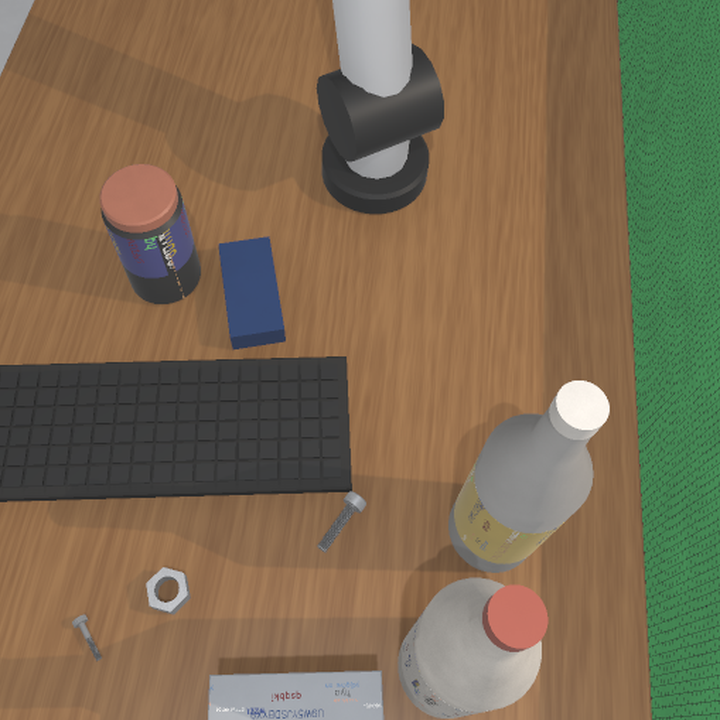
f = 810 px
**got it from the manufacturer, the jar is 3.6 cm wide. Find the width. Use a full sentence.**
The jar has a width of 3.6 cm.

